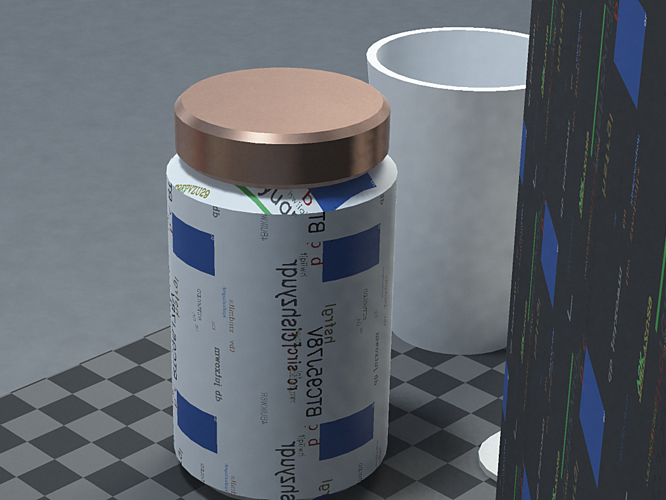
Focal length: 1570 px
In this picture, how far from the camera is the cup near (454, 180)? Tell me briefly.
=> The cup near (454, 180) sits 49 cm from the camera.
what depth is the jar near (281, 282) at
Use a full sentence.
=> The distance from the camera to the jar near (281, 282) is 40.4 cm.
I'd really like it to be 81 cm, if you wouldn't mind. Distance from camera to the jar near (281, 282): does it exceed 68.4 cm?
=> No
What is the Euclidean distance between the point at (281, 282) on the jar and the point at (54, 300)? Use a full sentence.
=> The Euclidean distance from the point at (281, 282) on the jar to the point at (54, 300) measures 231.4 cm.
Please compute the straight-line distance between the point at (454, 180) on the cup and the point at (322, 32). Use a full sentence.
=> Taking depth into account, the point at (454, 180) on the cup and the point at (322, 32) are 369.1 cm apart.
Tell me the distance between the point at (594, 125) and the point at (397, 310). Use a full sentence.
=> The segment joining the point at (594, 125) and the point at (397, 310) has a length of 25.4 cm.
